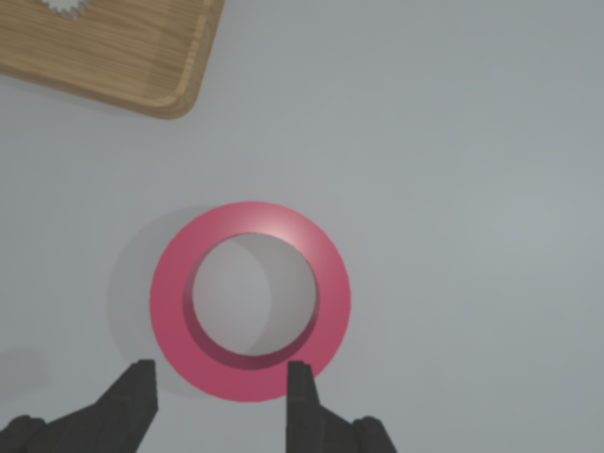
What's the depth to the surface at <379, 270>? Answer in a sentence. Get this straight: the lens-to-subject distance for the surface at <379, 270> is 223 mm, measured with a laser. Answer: In camera coordinates, the surface at <379, 270> has a depth of 223 mm.
